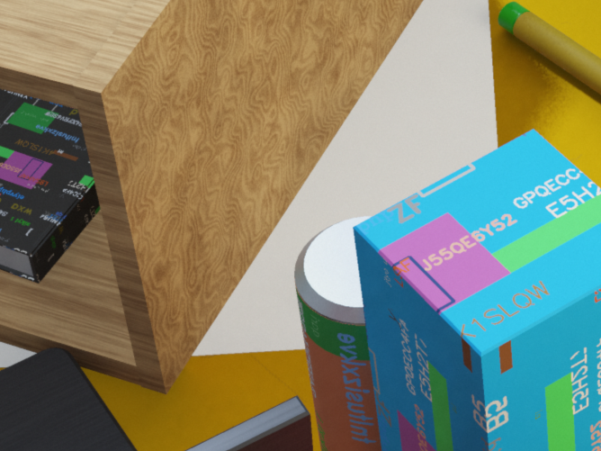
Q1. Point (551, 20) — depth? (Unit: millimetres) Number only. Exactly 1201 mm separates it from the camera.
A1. 1201

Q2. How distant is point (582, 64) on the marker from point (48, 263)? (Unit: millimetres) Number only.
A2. 260

